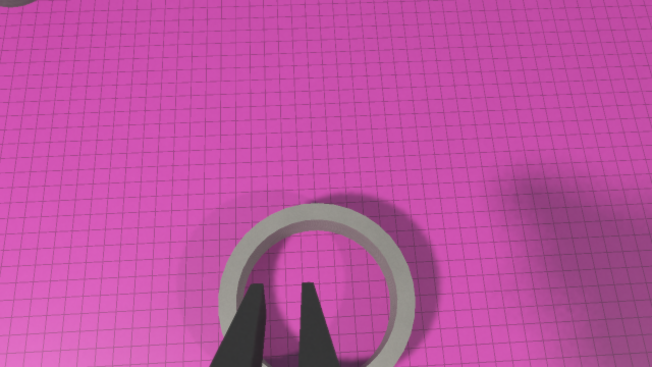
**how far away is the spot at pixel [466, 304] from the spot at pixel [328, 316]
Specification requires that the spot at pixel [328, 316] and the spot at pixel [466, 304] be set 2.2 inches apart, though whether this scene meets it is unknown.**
Somewhere around 2.8 inches.

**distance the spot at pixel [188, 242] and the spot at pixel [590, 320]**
I get 8.4 inches.

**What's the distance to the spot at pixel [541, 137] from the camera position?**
The depth is 11.8 inches.

